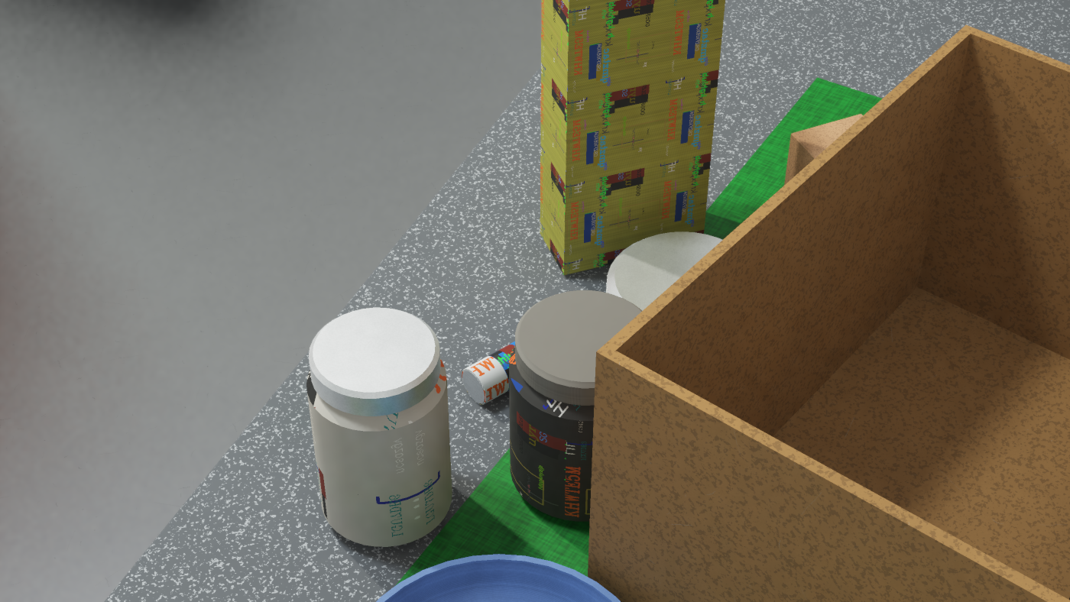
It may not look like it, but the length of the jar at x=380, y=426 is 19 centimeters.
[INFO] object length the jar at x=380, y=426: 19 centimeters.
